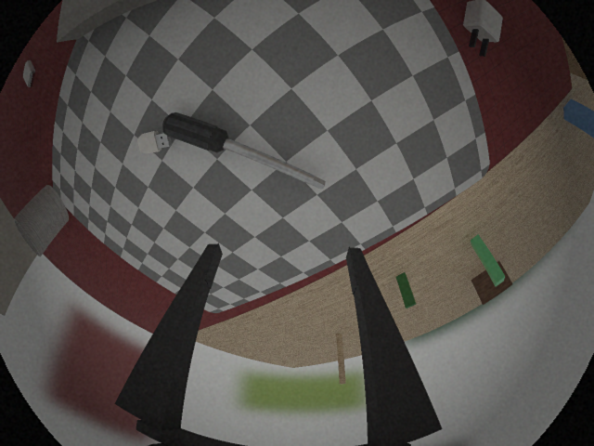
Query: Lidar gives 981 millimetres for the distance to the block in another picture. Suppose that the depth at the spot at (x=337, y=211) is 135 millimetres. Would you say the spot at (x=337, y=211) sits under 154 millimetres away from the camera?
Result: Yes
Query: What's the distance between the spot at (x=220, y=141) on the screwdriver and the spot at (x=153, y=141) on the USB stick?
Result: 50 millimetres
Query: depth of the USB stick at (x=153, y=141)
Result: 95 millimetres
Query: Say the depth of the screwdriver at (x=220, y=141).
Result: 92 millimetres
